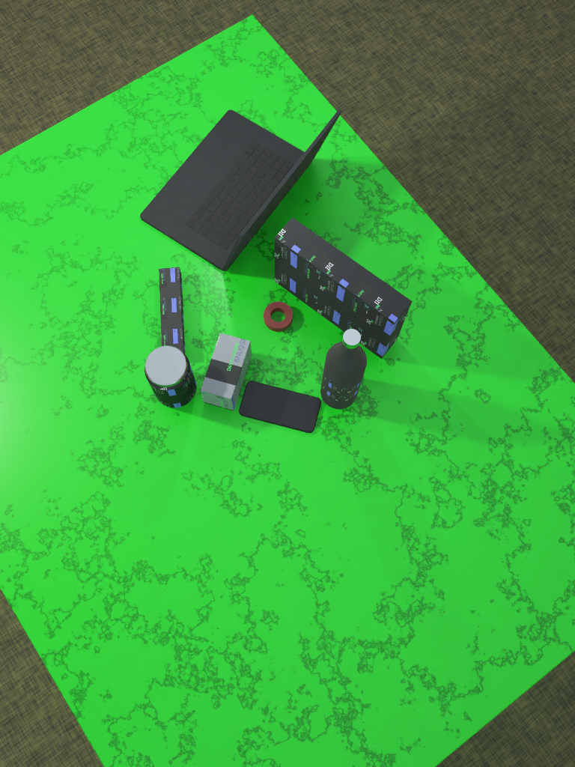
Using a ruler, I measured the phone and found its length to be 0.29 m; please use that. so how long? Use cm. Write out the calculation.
Physical size ≈ 29.0 cm (your figure)
There's nothing to calculate: the length is 29.0 cm.
